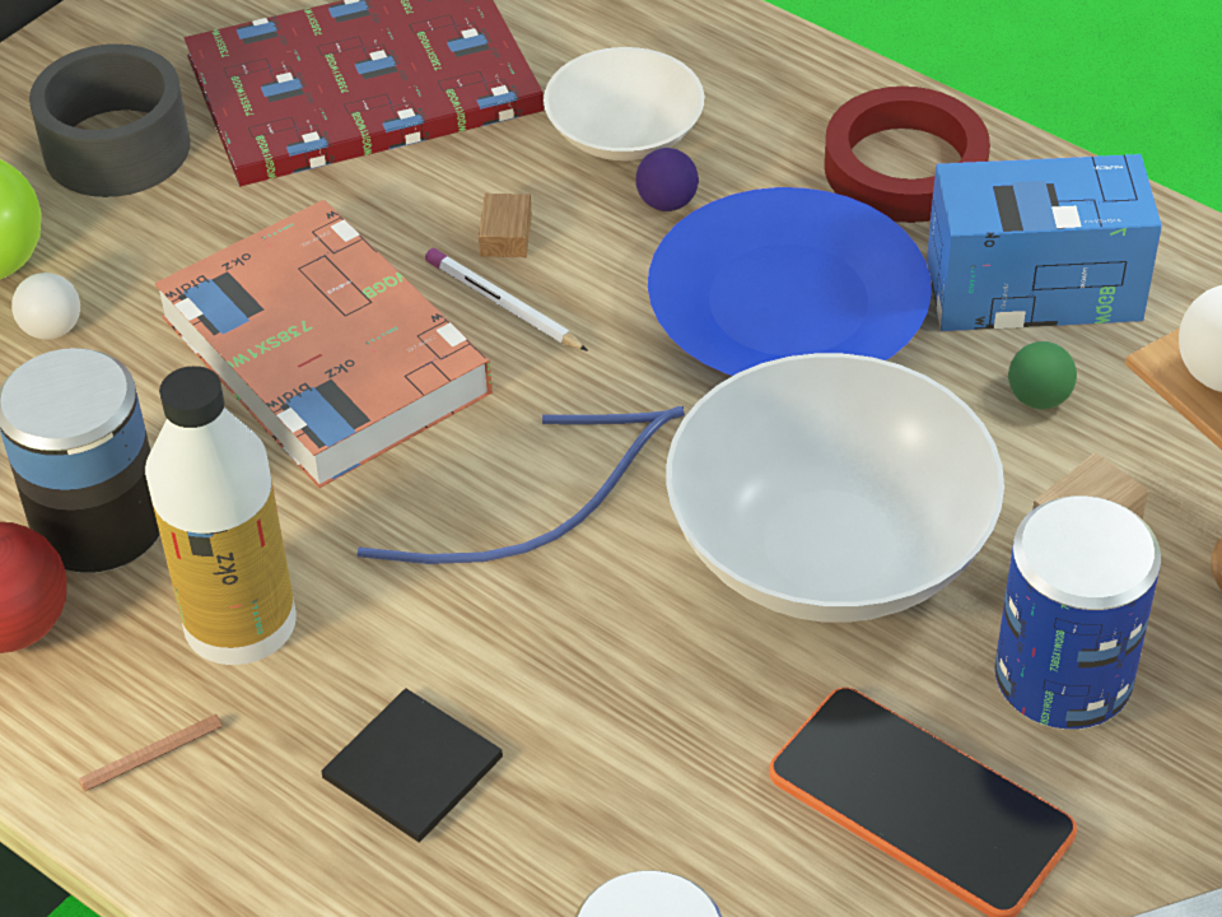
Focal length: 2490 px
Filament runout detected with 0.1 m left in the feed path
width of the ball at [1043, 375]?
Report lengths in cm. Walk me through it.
Depth ≈ 144.1 cm
Opposite edges: (1008, 375), (1076, 375)
Apparent span = 1076 − 1008 = 68 px
True span = depth × apparent span ÷ focal length = 144.1 × 68 ÷ 2490 = 3.9 cm
